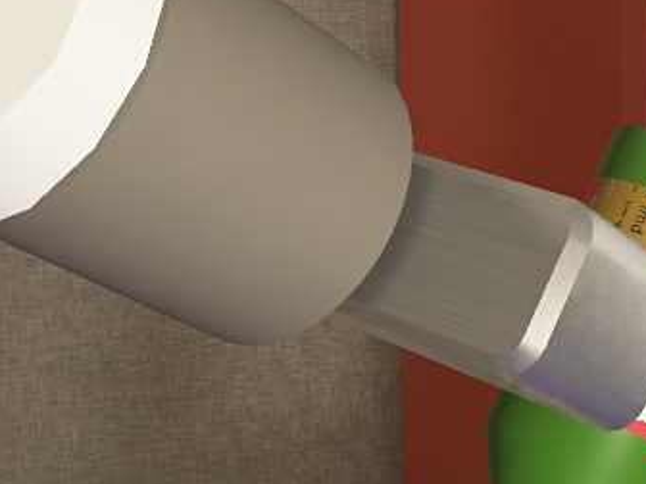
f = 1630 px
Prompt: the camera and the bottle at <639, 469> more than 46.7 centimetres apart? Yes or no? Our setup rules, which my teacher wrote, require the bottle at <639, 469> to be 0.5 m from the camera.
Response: No.

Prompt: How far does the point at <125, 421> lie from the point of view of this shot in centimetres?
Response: ~313.5 centimetres.

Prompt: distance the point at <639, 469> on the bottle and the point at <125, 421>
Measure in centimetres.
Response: ~279.6 centimetres.

